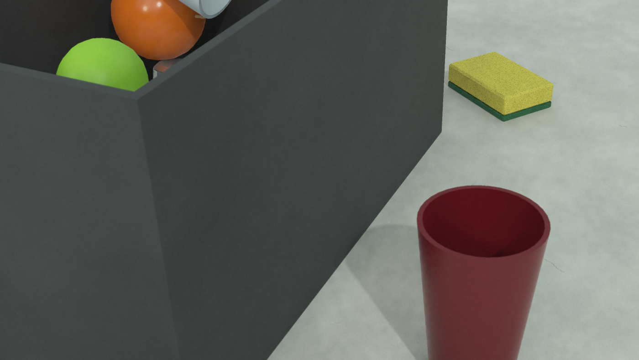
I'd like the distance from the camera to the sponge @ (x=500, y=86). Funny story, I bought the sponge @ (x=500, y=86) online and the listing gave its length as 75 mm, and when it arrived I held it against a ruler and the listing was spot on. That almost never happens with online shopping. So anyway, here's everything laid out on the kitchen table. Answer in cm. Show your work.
Actual span = 7.5 cm (given)
Edges: (455, 62), (541, 109)
Span in the image = √((541 - 455)² + (109 - 62)²) = 98 px
Focal length ≈ 860 px
Depth = focal length × actual span / span in the image = 860 × 7.5 / 98 = 65.8 cm
